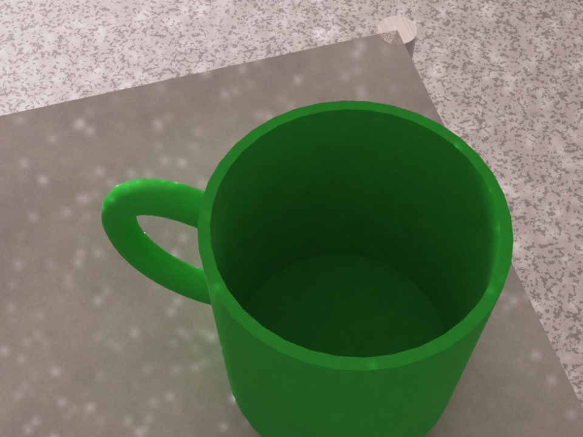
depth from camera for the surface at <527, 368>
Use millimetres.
254
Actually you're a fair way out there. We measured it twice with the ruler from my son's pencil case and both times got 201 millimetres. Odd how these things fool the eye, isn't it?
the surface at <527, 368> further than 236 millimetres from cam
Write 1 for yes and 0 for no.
0
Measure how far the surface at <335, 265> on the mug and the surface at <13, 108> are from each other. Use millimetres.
786
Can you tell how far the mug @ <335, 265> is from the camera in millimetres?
214
